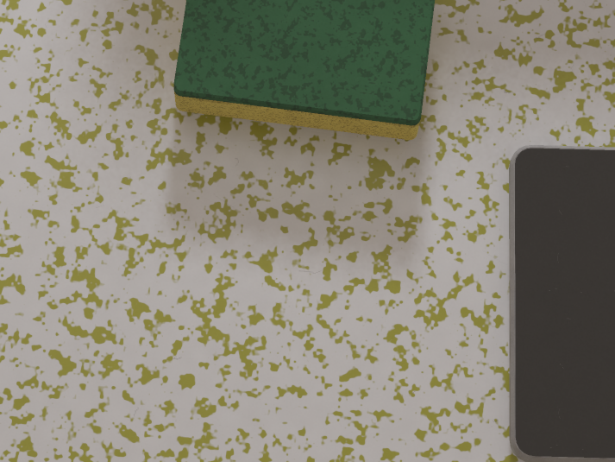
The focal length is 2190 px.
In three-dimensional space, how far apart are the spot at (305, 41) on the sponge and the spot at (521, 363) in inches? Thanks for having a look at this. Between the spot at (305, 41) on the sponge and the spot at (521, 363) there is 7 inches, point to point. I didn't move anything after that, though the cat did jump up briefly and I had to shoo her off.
7 inches
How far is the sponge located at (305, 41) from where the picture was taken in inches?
40 inches
